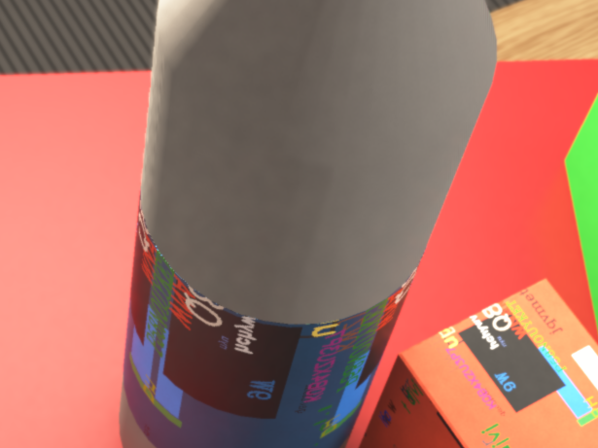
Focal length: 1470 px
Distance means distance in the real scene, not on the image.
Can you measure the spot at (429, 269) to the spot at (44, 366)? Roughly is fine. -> Somewhere around 0.17m.
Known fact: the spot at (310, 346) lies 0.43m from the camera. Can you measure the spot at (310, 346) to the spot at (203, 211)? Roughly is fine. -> Straight line: 0.06m.
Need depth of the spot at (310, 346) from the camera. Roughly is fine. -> It's 0.43m away.
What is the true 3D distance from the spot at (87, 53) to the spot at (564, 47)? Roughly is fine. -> 1.2m
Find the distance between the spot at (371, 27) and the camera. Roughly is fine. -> It's 0.34m away.
